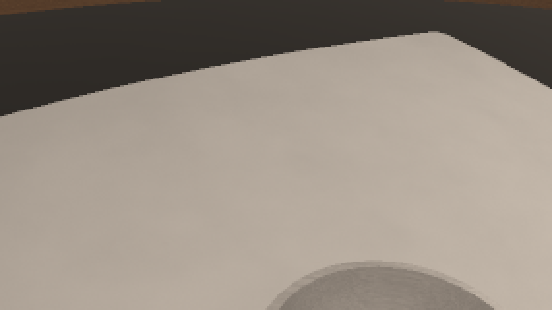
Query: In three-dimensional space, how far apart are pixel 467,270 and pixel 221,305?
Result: 10.1 cm
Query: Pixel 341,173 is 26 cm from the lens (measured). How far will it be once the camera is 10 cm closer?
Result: 16 cm
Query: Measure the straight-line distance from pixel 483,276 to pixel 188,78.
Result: 19 cm
